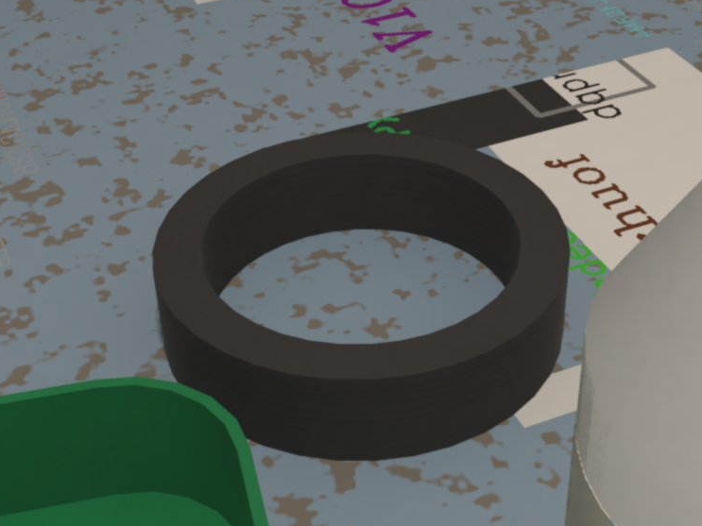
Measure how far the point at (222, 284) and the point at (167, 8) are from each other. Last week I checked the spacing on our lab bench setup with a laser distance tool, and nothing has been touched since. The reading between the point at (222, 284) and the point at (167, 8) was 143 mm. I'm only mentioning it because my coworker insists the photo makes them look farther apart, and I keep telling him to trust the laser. 143 mm
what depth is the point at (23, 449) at 225 mm
